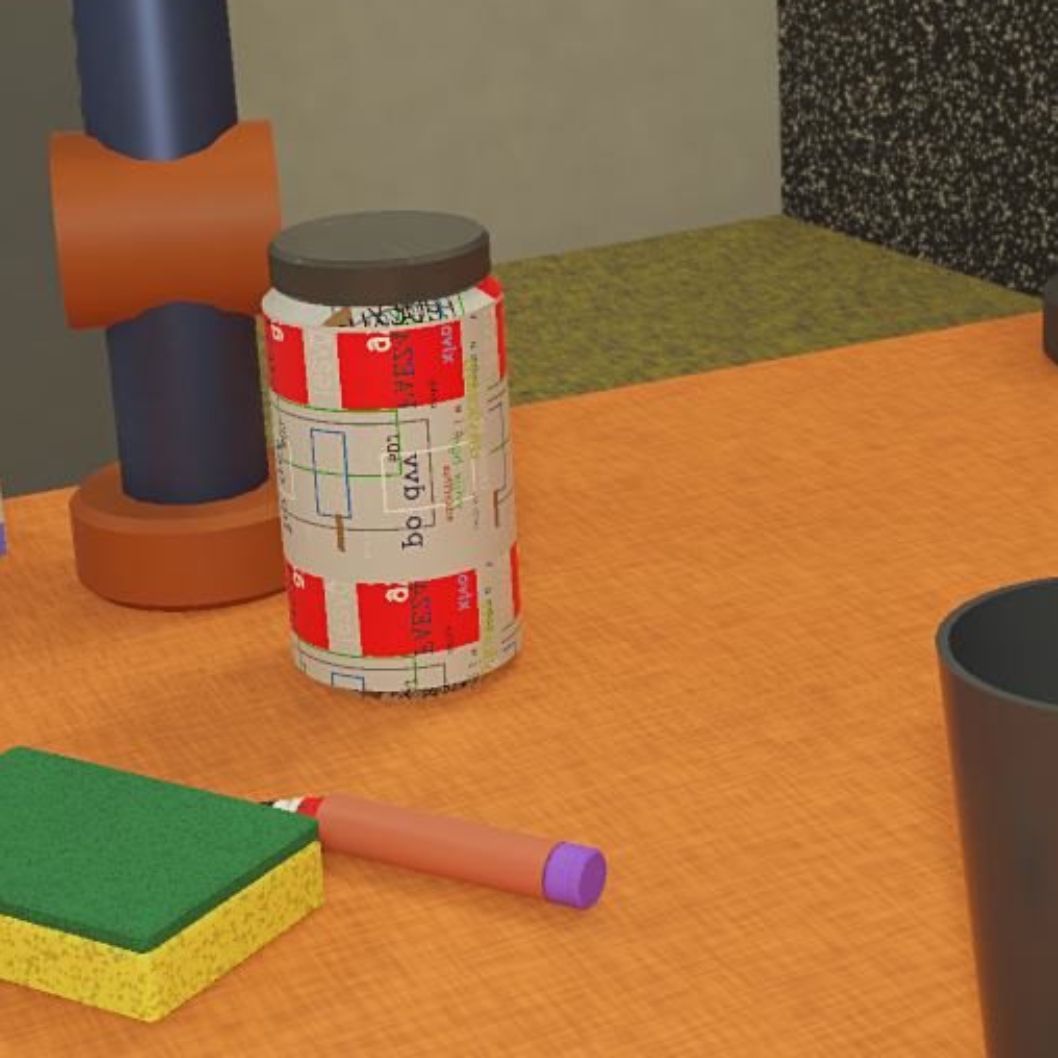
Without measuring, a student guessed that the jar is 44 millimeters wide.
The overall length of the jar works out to 160 millimeters.
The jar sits 802 millimeters from the camera.
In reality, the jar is 75 millimeters wide.
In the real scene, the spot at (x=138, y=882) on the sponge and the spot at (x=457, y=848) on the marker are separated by 88 millimeters, point to point.
